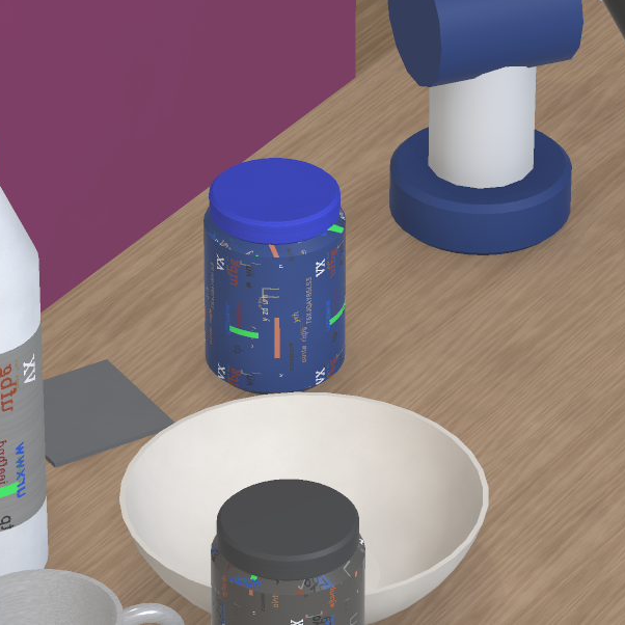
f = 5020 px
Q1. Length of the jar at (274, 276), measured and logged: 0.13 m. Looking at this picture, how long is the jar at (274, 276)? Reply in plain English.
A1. That's given as 0.13 m.

